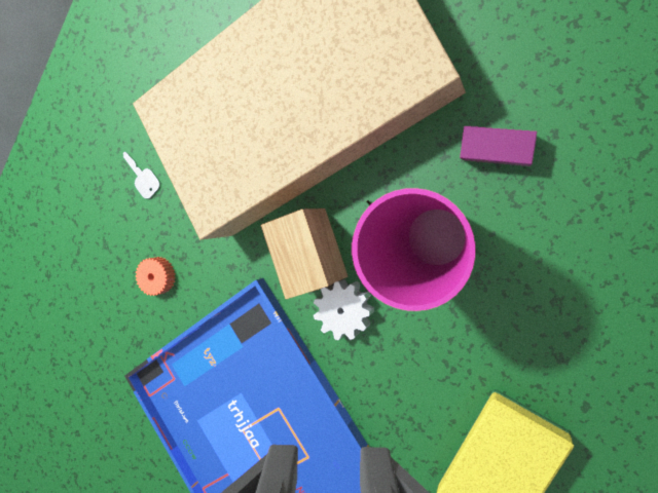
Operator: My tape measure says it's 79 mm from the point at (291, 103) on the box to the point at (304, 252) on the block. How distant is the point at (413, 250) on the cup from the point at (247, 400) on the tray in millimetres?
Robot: I get 149 mm.
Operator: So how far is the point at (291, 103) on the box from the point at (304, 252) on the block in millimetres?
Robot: I get 79 mm.
